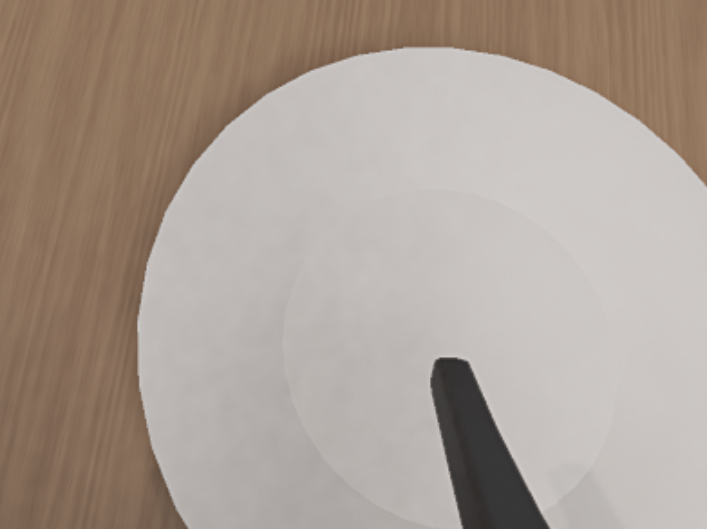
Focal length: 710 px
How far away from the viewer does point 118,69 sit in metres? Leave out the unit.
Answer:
0.195
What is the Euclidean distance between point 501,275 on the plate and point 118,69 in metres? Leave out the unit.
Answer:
0.121
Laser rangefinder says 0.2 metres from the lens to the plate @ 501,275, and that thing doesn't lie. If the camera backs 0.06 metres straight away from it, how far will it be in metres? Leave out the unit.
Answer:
0.26
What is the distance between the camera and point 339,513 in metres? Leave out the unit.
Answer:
0.167
